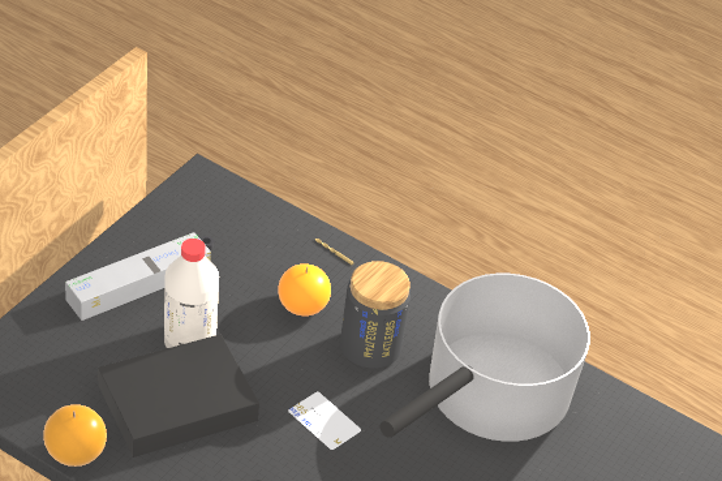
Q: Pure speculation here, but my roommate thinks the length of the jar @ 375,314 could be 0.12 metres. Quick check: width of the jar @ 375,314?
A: about 0.08 metres
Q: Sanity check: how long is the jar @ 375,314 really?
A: about 0.14 metres
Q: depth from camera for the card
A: about 2.22 metres
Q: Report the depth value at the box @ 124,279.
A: about 2.29 metres
